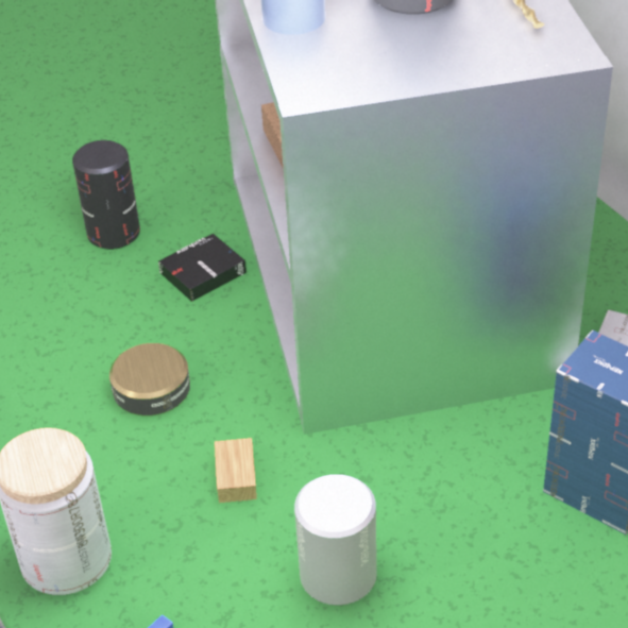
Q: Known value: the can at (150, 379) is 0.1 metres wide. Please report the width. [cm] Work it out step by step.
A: True span ≈ 10.0 cm (from the question)
So the width is 10.0 cm.
